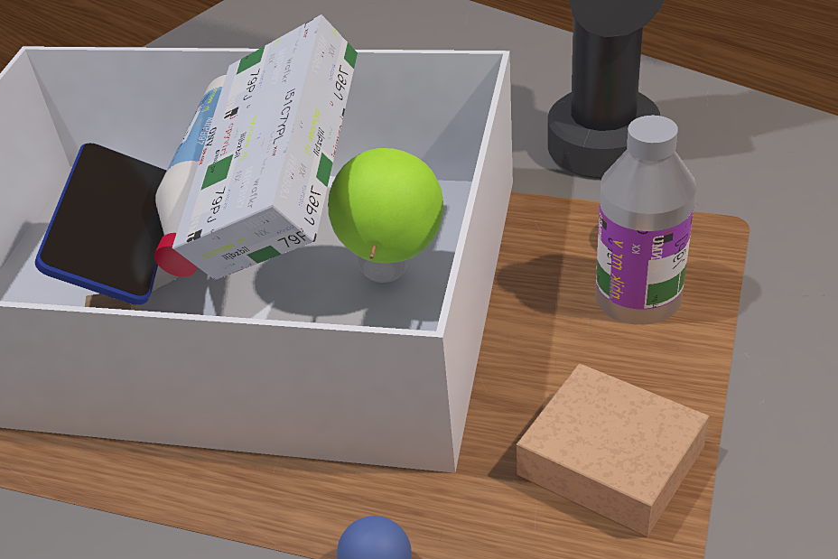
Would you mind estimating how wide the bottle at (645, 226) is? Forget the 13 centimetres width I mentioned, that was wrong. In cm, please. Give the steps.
Distance ≈ 68.7 cm
Edge pixels: (599, 216), (691, 223)
Apparent size = √((691 - 599)² + (223 - 216)²) = 92 px
Focal length ≈ 1060 px
Actual size = distance · apparent size / focal length = 68.7 · 92 / 1060 = 6.0 cm
